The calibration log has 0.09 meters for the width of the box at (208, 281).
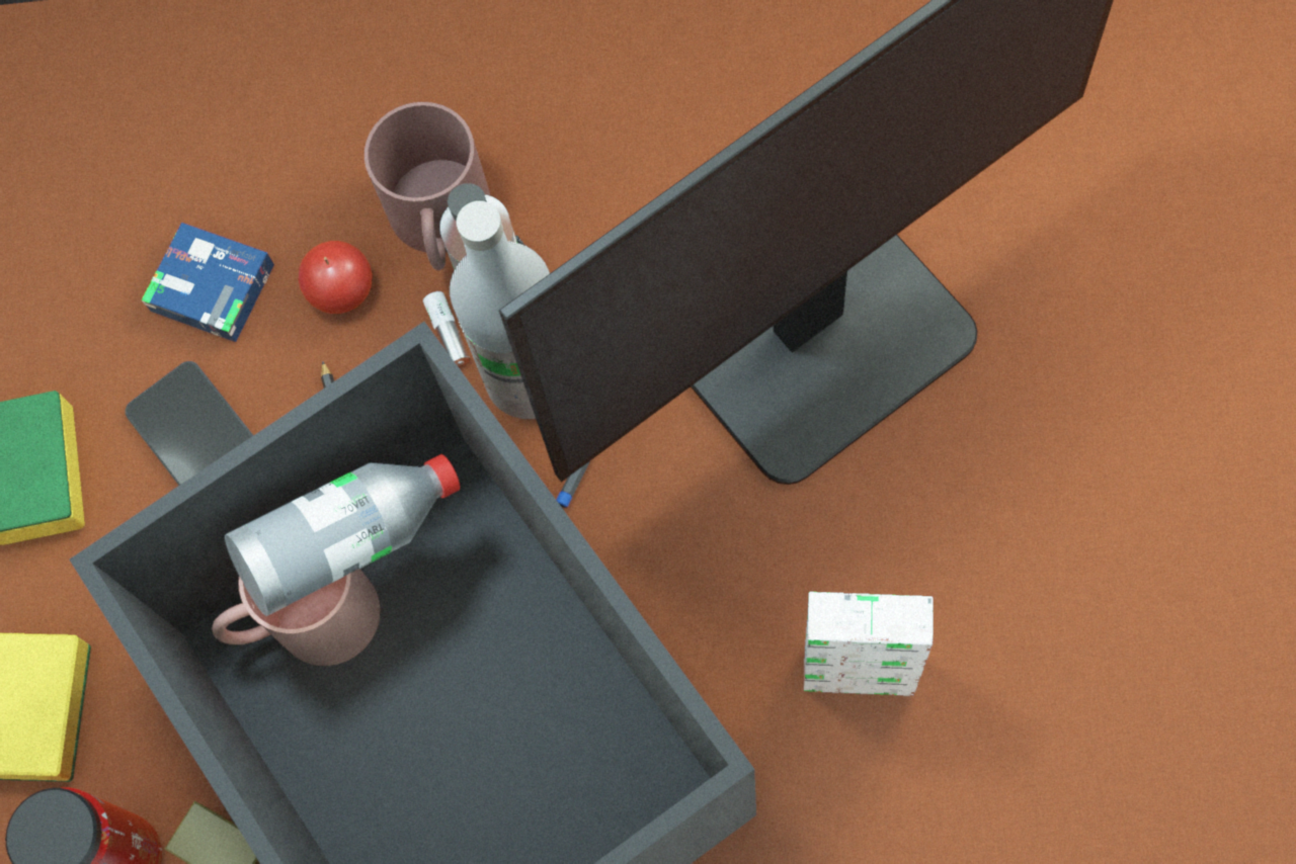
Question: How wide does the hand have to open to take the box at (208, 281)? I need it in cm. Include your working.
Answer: Physical size ~ 9.0 cm (given)
Answer: 9.0 cm
